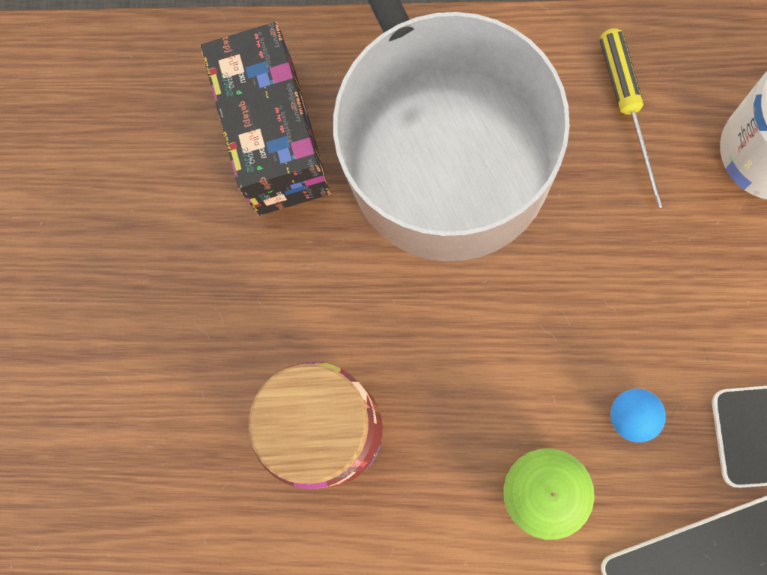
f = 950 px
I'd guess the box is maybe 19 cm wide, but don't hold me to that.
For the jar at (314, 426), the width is 9.5 cm.
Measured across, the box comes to 6.4 cm.
